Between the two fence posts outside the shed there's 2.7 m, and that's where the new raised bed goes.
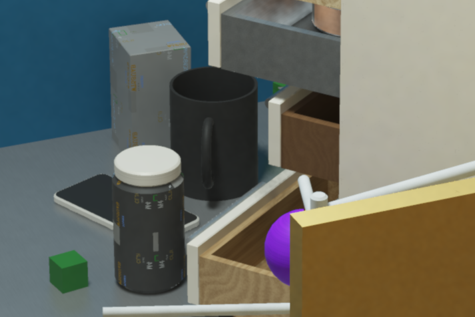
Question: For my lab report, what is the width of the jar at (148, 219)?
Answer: 0.07 m

